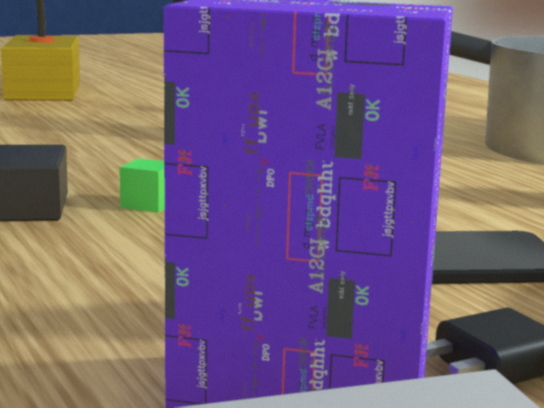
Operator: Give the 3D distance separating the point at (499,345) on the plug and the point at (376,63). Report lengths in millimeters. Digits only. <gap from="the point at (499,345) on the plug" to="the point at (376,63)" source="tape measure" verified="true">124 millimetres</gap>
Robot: 124
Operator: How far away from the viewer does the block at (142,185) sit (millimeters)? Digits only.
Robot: 542
